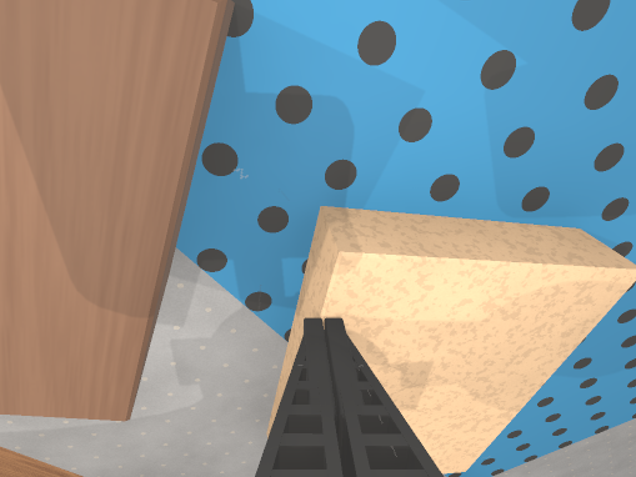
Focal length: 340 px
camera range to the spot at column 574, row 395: 0.22m.
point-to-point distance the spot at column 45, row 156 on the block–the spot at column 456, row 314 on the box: 0.11m.
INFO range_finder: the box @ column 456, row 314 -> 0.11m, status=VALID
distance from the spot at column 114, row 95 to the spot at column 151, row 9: 0.01m.
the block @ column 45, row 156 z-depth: 0.04m.
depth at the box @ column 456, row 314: 0.11m.
